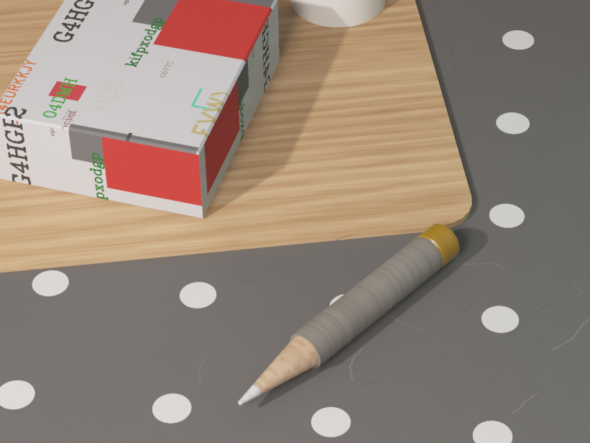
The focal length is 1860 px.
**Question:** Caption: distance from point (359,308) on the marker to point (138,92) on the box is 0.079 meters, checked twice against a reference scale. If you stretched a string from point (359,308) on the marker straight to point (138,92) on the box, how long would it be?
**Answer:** 0.079 meters

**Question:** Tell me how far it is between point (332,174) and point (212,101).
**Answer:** ~0.035 meters

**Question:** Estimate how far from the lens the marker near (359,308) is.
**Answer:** ~0.408 meters

